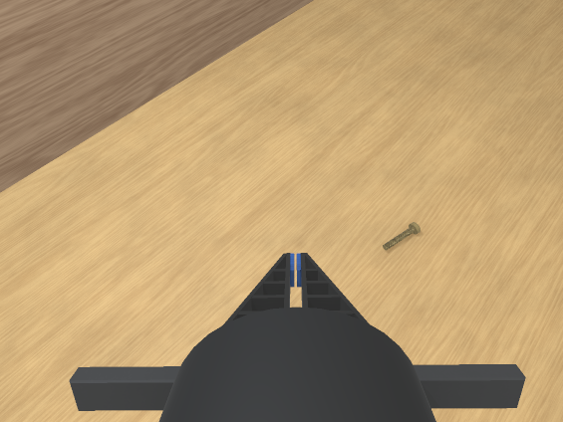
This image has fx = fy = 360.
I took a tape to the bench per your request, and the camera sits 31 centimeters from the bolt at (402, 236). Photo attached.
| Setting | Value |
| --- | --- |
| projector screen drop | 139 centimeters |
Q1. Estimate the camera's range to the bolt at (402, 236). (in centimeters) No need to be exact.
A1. 31

